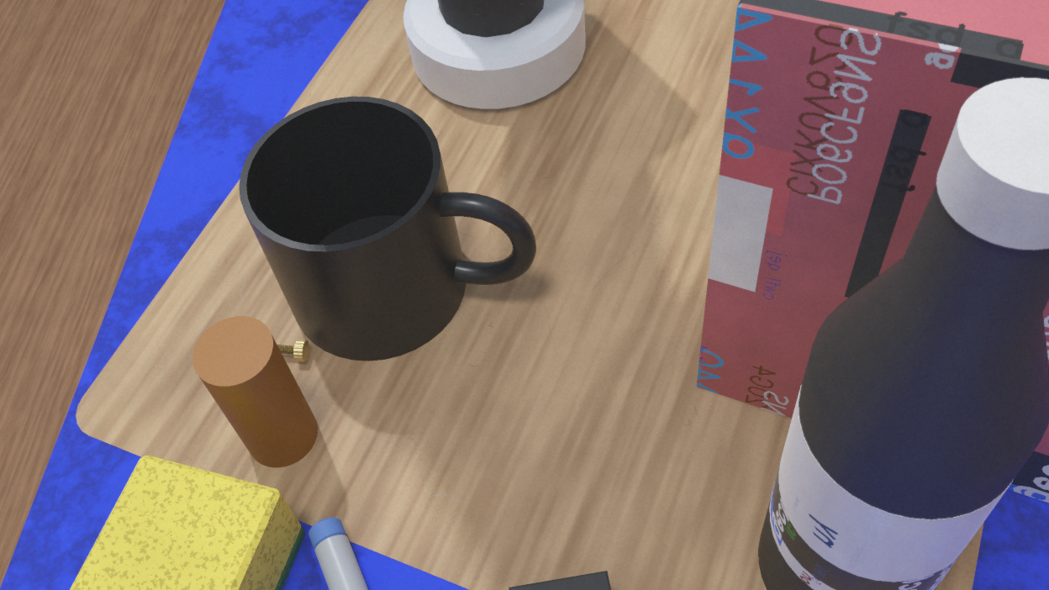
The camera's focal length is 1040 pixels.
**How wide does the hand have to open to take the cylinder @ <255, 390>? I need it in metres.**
0.029 m

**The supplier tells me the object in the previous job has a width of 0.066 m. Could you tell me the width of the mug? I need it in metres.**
0.084 m

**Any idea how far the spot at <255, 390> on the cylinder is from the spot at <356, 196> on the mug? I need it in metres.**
0.132 m

